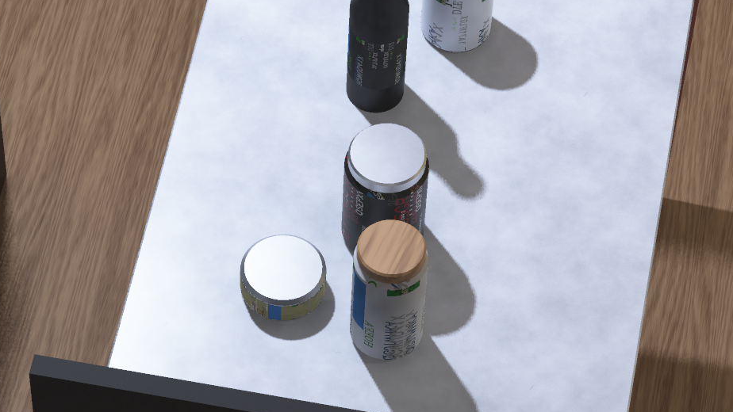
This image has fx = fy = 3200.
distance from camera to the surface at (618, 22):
3.39 m
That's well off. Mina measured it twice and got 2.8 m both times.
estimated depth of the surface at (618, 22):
2.8 m
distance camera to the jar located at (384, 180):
2.56 m
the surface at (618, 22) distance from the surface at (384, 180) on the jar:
0.35 m
